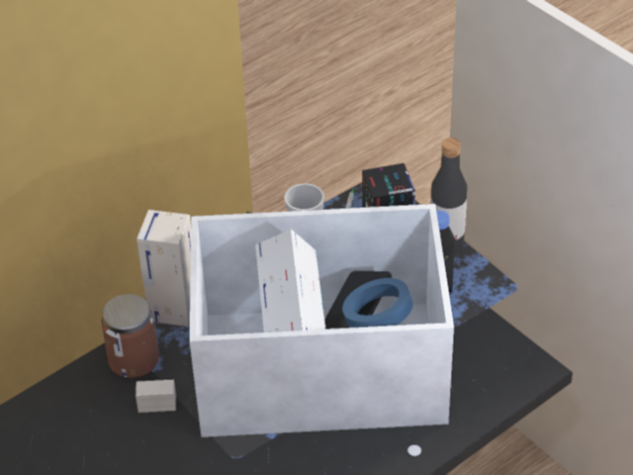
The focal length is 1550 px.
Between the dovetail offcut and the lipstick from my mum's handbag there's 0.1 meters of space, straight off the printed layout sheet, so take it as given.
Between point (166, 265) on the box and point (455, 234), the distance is 0.5 meters.
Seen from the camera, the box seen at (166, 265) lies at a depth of 2.45 meters.
